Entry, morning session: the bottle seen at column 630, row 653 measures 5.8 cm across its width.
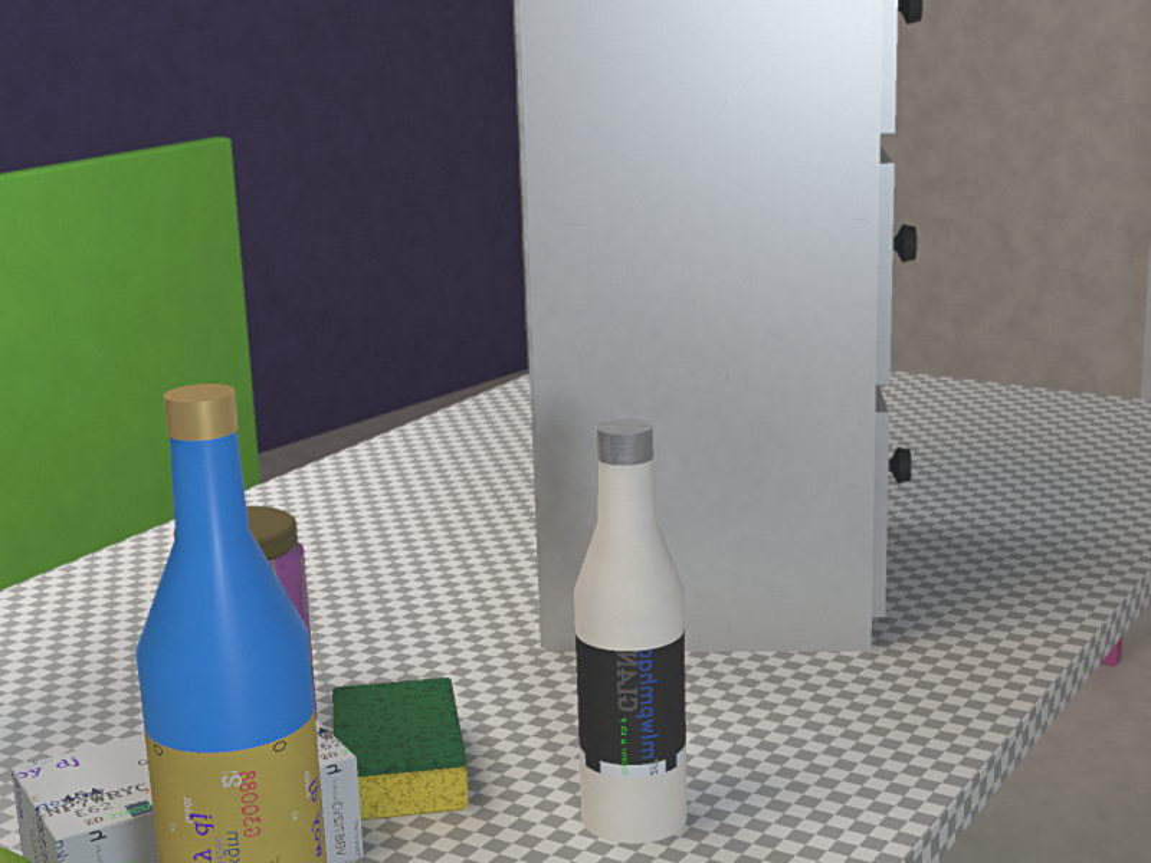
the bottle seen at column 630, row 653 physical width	5.8 cm.
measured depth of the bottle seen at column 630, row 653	93.3 cm.
